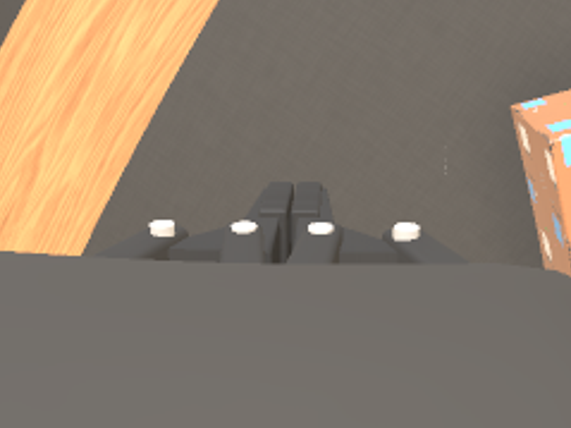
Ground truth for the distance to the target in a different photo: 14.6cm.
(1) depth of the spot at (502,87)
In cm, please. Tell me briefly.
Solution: 29cm.
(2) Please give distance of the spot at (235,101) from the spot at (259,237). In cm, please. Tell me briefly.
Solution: I'd say 22.8cm.
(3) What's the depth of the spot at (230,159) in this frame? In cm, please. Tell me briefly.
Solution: The depth is 33.1cm.
